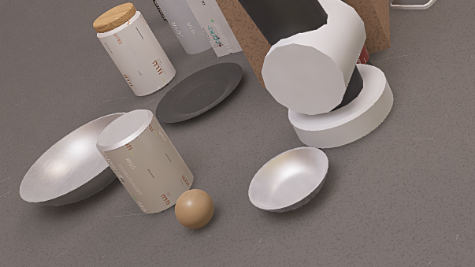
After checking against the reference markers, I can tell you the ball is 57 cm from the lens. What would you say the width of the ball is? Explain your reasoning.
Distance = 57.0 cm (from the question)
Edges: (180, 222), (208, 195)
Size in pixels = sqrt((208 - 180)**2 + (222 - 195)**2) = 39 px
Focal length ~ 610 px
True size = distance * size in pixels / focal length = 57.0 * 39 / 610 = 3.6 cm
